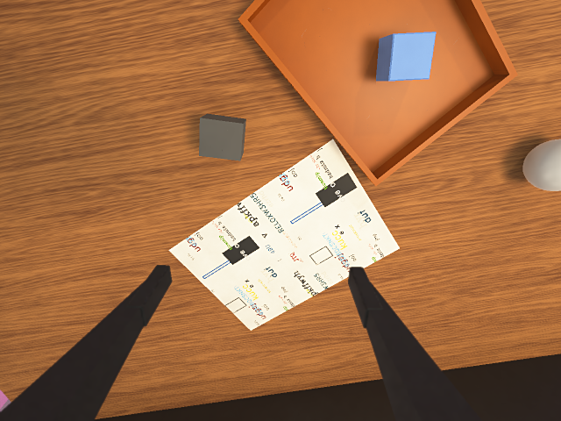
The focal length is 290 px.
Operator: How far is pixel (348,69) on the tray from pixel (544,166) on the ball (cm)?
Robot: About 27.3 cm, straight-line.
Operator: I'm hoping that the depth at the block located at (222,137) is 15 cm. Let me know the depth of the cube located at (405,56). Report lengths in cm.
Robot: Somewhere near 30.8 cm.
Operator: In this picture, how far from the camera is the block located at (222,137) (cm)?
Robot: Depth: 34.2 cm.
